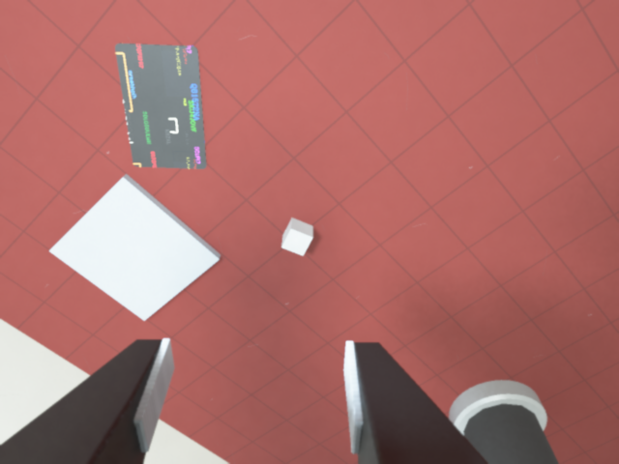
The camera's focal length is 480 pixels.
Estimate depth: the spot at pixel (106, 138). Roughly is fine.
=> Roughly 35 cm.
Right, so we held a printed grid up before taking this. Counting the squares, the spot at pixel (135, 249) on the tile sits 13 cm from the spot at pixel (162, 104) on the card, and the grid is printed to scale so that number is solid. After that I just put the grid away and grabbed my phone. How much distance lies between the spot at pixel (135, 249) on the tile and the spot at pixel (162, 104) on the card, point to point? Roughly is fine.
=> 13 cm.
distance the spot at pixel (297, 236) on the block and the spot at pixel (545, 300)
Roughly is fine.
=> Roughly 24 cm.
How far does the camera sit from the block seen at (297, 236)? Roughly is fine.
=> Roughly 39 cm.
